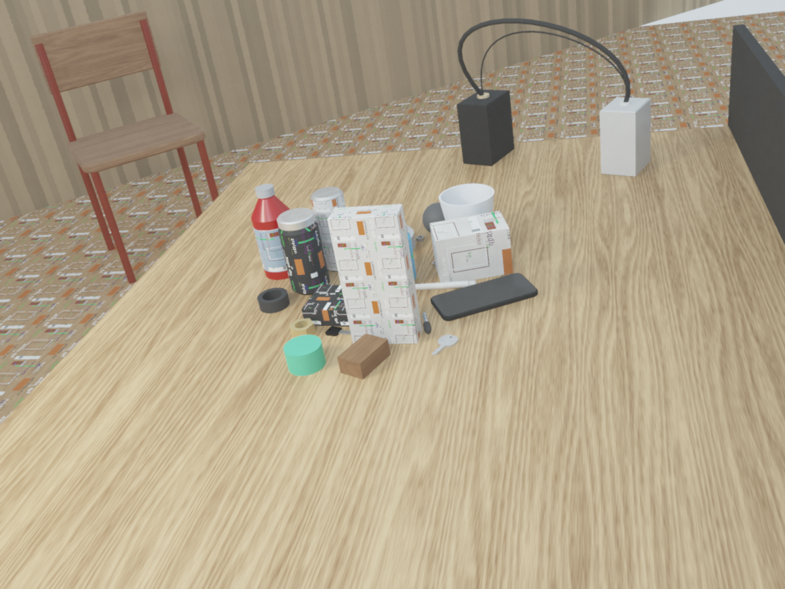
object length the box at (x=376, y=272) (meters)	0.189
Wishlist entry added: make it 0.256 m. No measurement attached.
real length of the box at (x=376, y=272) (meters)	0.189
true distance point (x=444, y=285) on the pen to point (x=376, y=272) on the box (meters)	0.192
